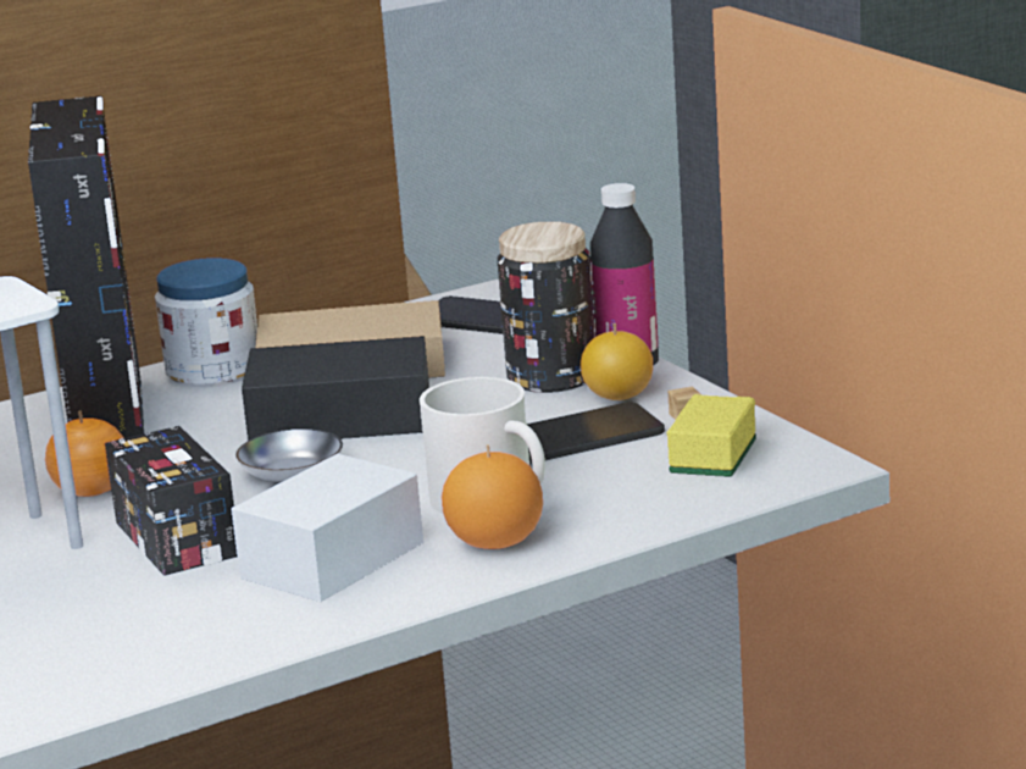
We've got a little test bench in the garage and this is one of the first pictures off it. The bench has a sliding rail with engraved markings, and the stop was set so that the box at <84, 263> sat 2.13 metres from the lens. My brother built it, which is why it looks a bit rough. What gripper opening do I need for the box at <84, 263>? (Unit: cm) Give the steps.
Depth = 213.0 cm (as stated)
Endpoints: (46, 274), (124, 263)
Size in the image = √((124 - 46)² + (274 - 263)²) = 79 px
Focal length ≈ 2550 px
Physical size = depth · size in the image / focal length = 213.0 · 79 / 2550 = 6.6 cm
